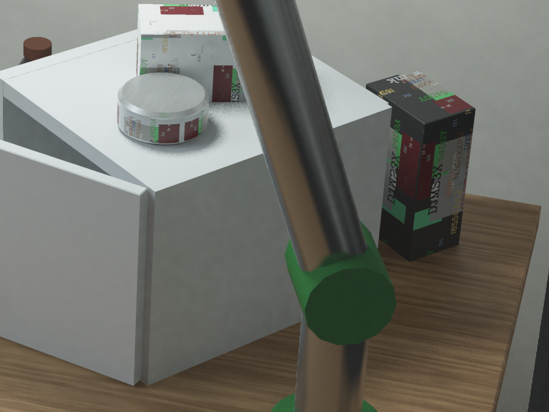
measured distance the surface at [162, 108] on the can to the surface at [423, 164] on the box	0.33 metres
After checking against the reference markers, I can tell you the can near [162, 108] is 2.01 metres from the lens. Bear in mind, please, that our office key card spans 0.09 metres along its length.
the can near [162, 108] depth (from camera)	2.01 metres
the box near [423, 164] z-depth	2.21 metres
